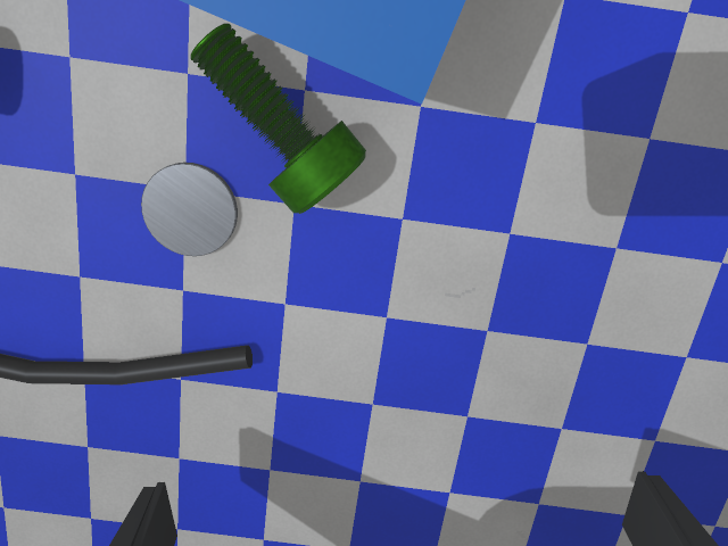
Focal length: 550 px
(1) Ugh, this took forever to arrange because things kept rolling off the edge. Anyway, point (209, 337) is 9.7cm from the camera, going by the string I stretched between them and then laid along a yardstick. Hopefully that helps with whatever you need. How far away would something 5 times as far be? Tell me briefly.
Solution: Going by the figure you gave, it's 48.5cm.
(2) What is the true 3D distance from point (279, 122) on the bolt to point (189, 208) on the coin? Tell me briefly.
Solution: The Euclidean distance from point (279, 122) on the bolt to point (189, 208) on the coin measures 2.3cm.
